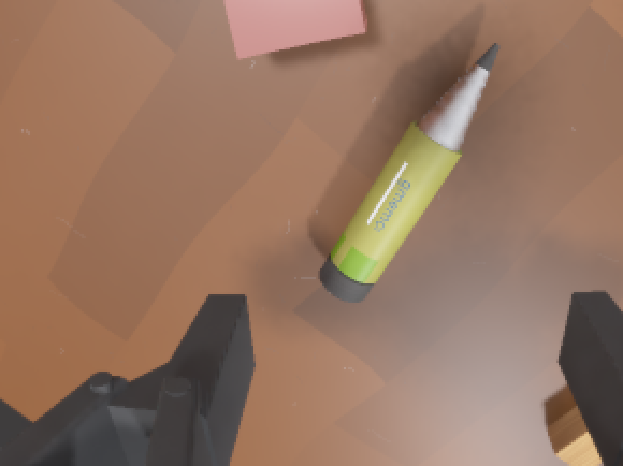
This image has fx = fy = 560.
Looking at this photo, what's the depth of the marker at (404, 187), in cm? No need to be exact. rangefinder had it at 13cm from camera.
13
